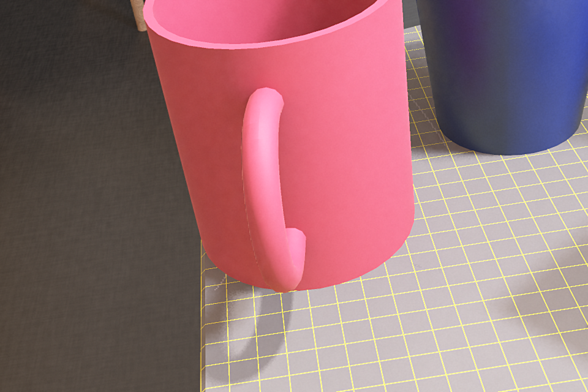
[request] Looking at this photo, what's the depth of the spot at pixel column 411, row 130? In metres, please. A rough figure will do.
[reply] 0.36 metres
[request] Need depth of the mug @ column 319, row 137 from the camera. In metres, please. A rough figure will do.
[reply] 0.25 metres
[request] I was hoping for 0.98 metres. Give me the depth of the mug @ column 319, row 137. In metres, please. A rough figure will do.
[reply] 0.25 metres
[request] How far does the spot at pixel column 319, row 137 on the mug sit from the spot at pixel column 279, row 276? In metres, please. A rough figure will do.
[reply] 0.04 metres
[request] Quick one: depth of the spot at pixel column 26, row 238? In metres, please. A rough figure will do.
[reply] 1.41 metres
